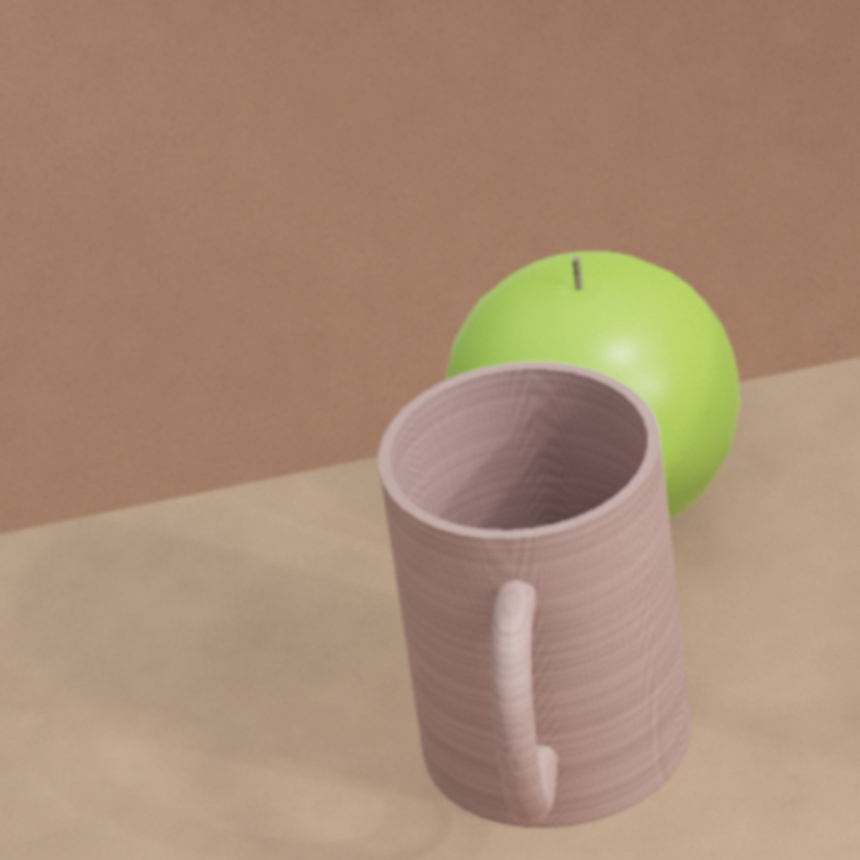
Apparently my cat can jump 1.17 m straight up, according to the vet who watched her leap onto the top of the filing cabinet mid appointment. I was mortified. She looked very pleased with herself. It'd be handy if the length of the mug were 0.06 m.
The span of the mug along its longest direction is 0.12 m.
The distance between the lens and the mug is 1.31 m.
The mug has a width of 0.07 m.
